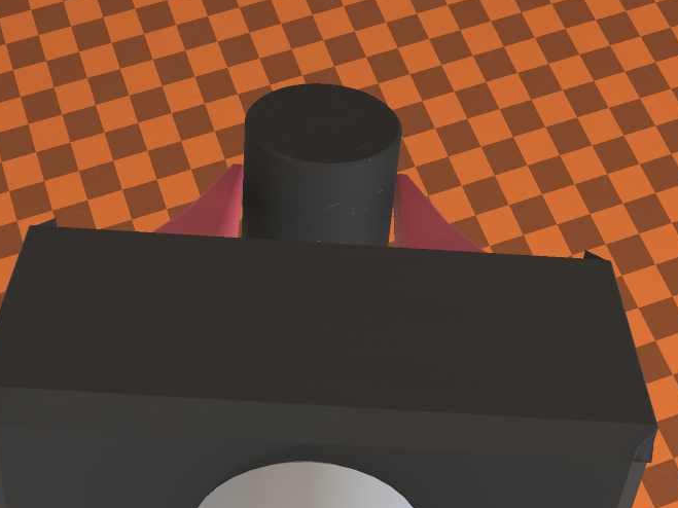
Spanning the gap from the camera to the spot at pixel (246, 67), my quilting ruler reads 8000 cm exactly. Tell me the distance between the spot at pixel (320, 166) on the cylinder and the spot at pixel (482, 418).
10 cm
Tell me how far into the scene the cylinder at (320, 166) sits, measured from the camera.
30 cm
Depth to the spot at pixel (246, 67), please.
8000 cm can't be right. It looks like about 150.5 cm.
